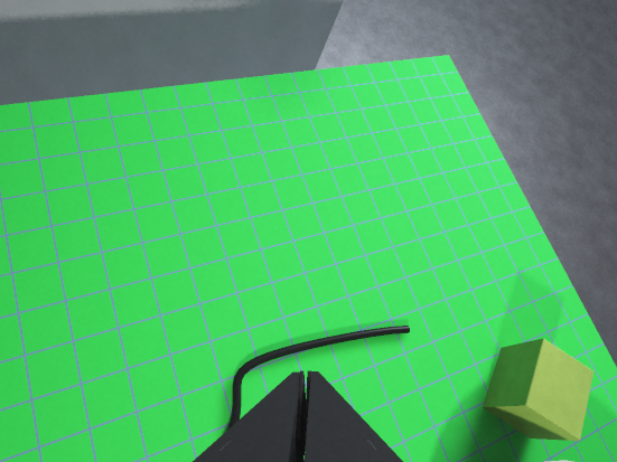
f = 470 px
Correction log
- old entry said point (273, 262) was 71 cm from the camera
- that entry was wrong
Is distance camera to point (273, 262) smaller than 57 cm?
yes

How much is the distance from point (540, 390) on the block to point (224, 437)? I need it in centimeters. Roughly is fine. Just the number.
29

